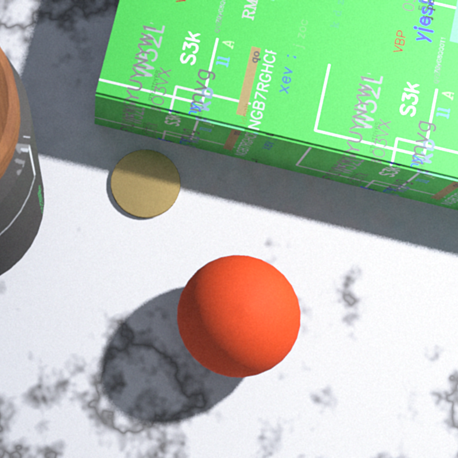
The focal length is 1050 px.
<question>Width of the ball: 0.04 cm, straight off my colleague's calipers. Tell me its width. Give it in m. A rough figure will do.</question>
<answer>It looks closer to 0.04 m, so I'd double-check that 0.04 cm.</answer>
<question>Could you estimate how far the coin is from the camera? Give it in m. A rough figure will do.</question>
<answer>About 0.37 m.</answer>
